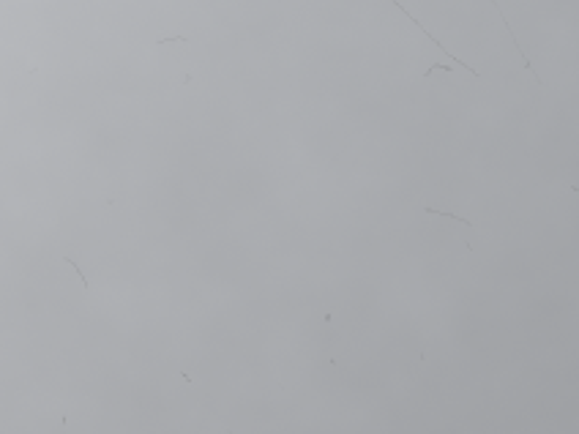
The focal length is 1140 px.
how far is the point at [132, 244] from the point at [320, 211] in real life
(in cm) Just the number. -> 7.7
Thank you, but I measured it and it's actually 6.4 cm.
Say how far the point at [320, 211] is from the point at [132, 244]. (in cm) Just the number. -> 6.4
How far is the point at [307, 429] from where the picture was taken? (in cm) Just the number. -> 38.7
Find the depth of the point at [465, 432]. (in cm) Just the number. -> 37.9
